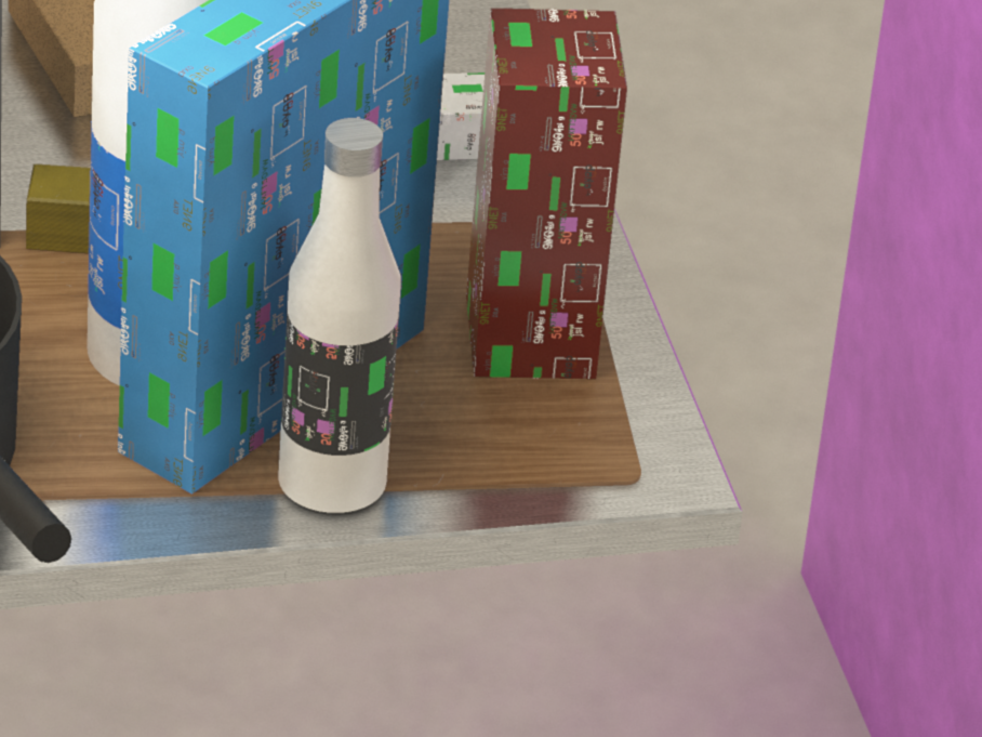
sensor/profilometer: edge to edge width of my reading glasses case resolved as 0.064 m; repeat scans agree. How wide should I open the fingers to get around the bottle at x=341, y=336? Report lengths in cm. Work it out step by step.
Distance ~ 235.3 cm
Edges: (288, 312), (397, 318)
Size in the image = sqrt((397 - 288)**2 + (318 - 312)**2) = 109 px
Focal length ~ 4400 px
Actual size = distance * size in the image / focal length = 235.3 * 109 / 4400 = 5.8 cm
